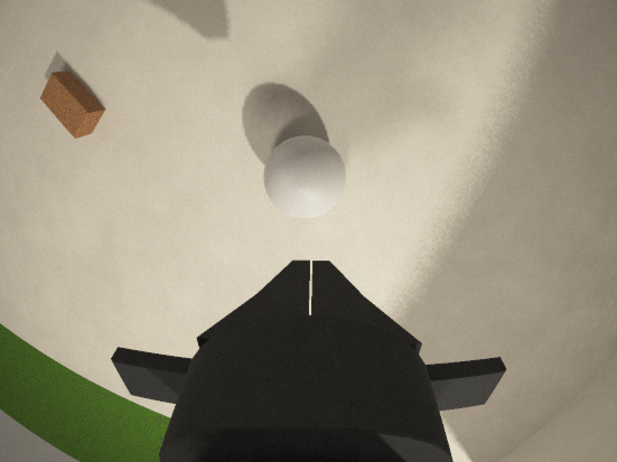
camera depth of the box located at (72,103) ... 8 inches.
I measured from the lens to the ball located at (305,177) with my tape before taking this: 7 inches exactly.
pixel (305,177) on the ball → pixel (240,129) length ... 3 inches.
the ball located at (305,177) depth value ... 7 inches.
